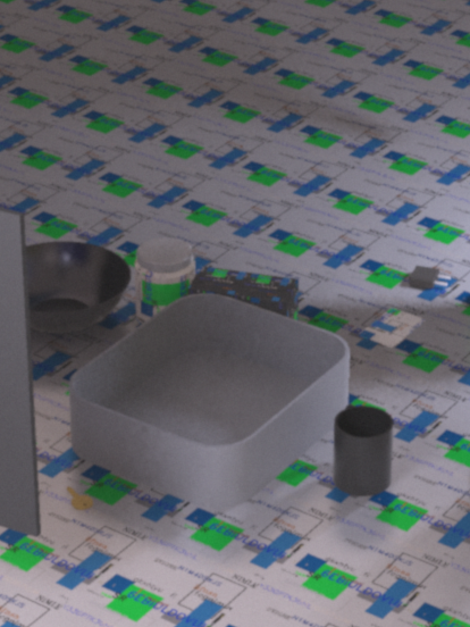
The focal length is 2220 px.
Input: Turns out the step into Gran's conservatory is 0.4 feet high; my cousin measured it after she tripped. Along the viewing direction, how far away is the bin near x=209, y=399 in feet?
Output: about 9.1 feet
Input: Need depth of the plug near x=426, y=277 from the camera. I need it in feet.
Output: about 9.9 feet
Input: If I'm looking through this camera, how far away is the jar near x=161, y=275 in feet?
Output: about 9.4 feet
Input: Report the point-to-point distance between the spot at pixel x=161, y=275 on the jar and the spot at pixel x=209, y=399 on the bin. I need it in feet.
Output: about 0.6 feet
